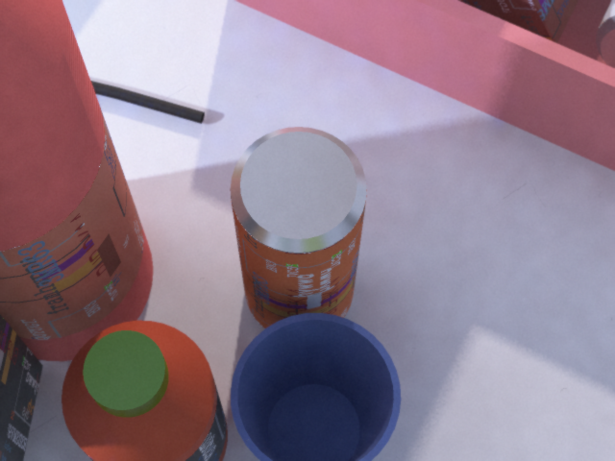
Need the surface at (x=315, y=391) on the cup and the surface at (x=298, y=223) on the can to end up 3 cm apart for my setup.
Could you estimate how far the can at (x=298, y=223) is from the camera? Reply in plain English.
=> Relative to the camera, the can at (x=298, y=223) sits at a depth of 45.2 cm.
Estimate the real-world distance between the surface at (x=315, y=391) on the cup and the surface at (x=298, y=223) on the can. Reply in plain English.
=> The direct distance between the surface at (x=315, y=391) on the cup and the surface at (x=298, y=223) on the can works out to 13.5 cm.
